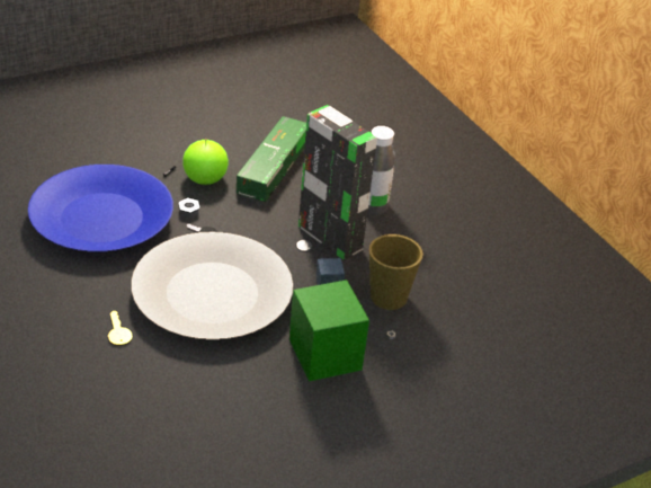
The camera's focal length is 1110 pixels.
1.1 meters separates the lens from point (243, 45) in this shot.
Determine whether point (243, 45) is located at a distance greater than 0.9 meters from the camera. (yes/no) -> Yes.
